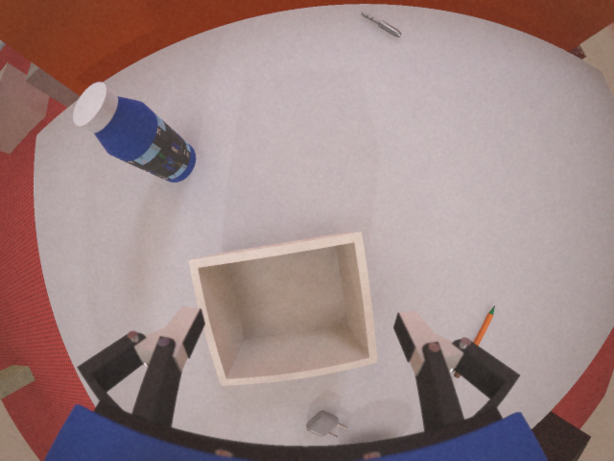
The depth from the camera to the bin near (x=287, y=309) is 228 millimetres.
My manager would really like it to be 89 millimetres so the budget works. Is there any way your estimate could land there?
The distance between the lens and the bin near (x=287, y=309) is 228 millimetres.
